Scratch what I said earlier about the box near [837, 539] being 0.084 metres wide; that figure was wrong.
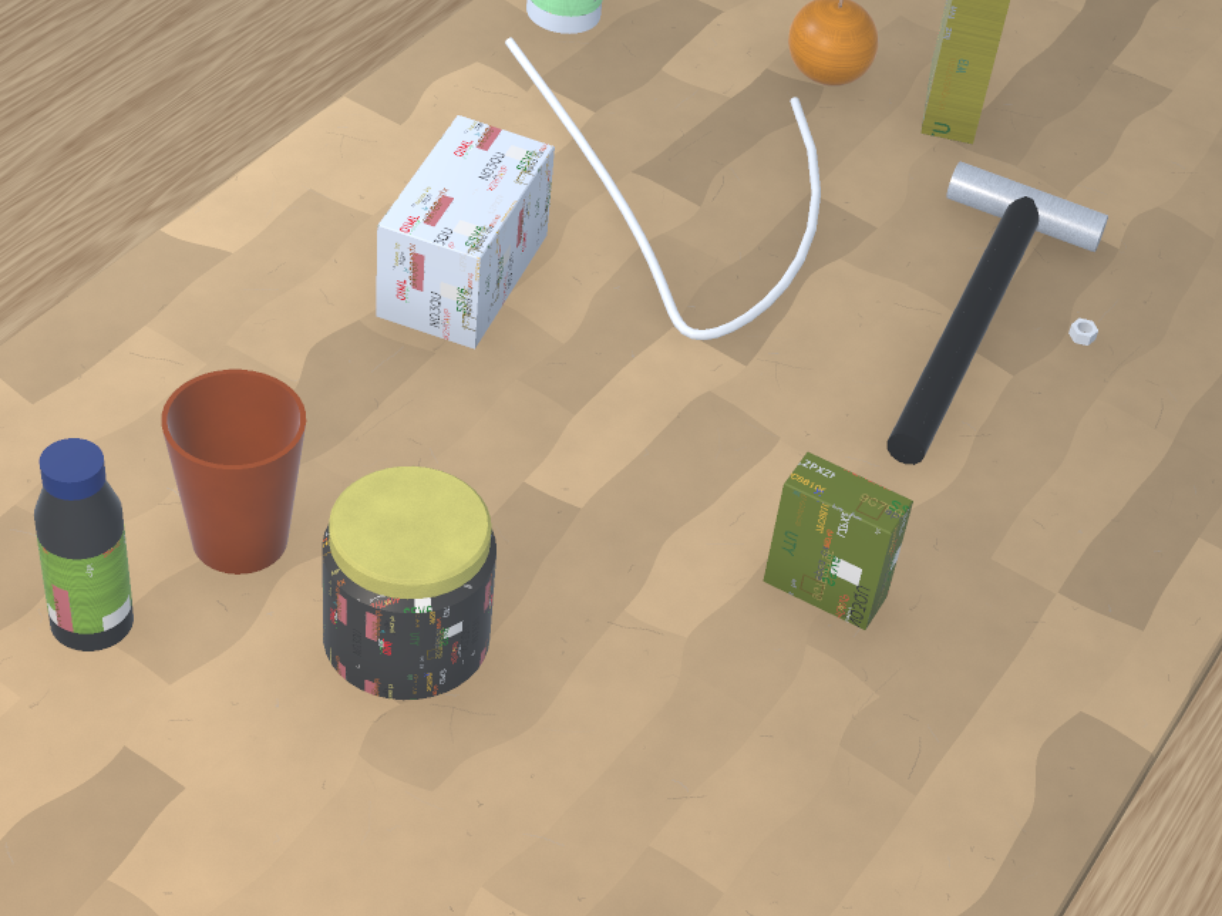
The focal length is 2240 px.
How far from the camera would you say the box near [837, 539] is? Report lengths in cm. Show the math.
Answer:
Actual size: about 7.2 cm
Opposite edges: (778, 513), (894, 568)
Size in the image = sqrt((894 - 778)^2 + (568 - 513)^2) = 128 px
Depth = focal length * actual size / size in the image = 2240 * 7.2 / 128 = 126.0 cm
